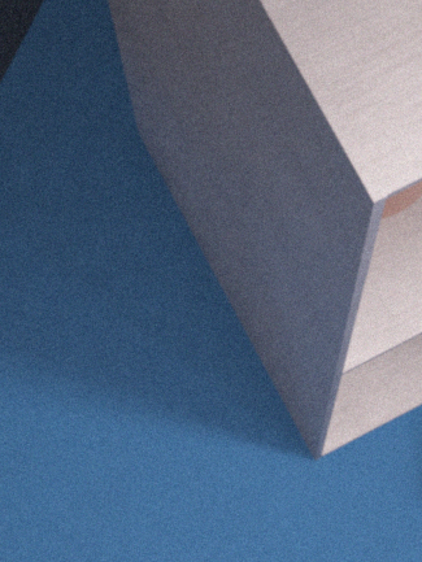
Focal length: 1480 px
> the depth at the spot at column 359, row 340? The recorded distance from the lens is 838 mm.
838 mm
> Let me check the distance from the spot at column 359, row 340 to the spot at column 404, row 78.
313 mm
